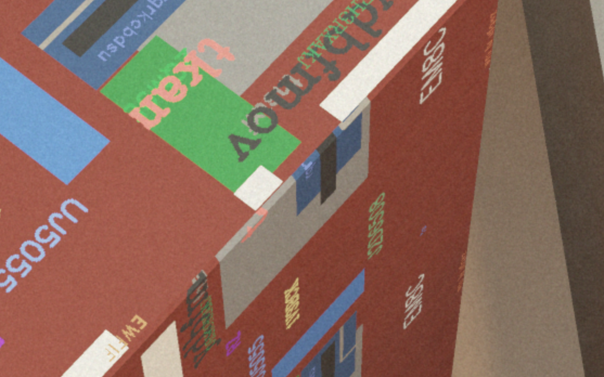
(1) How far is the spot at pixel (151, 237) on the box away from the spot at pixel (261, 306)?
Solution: 33 mm.
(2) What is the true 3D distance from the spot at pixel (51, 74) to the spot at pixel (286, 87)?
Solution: 34 mm.
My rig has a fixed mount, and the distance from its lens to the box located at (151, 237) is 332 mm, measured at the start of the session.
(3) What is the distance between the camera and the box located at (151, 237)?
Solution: 332 mm.
